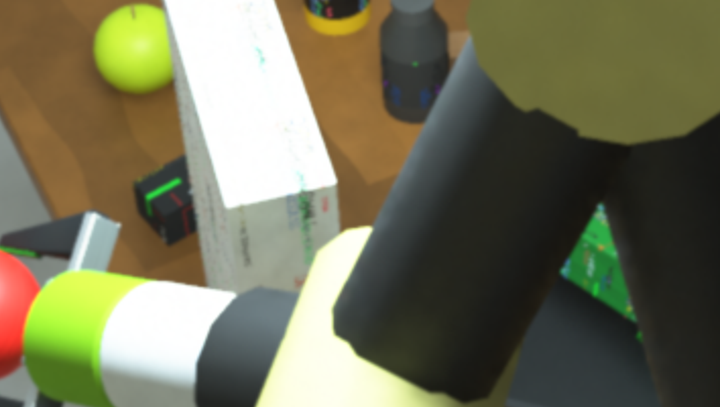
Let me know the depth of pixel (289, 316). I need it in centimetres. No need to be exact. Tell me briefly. It's roughly 78 centimetres from the lens.
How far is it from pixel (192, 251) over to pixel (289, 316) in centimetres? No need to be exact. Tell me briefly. Around 57 centimetres.
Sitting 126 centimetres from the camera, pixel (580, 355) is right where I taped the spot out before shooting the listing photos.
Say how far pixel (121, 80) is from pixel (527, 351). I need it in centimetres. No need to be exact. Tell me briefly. It comes to 36 centimetres.
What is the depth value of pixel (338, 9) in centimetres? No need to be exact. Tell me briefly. It's 146 centimetres away.
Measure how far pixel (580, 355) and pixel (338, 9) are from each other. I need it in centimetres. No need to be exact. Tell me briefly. It comes to 35 centimetres.
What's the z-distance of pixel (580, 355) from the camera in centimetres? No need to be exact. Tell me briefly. The depth is 126 centimetres.
